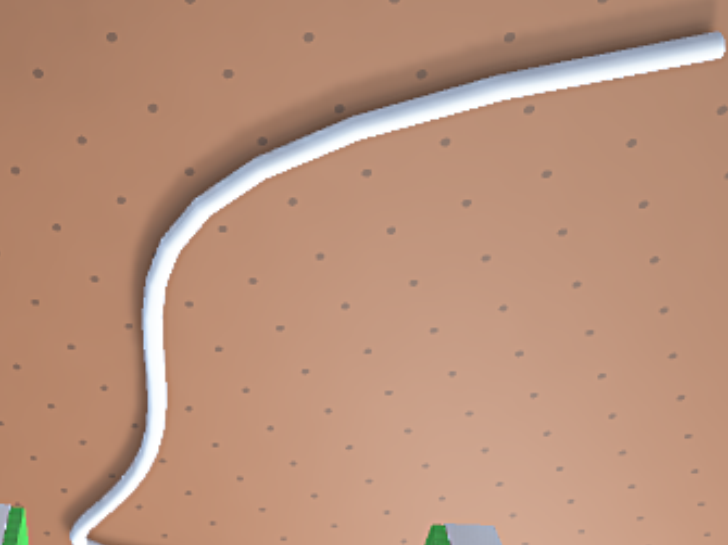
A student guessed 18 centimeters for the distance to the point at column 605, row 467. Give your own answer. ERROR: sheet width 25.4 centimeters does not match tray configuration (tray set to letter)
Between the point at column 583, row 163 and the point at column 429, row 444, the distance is 12.4 centimeters.
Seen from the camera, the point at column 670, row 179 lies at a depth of 25.7 centimeters.
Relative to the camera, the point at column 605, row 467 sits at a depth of 34.1 centimeters.
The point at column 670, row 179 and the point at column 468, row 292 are 6.4 centimeters apart.
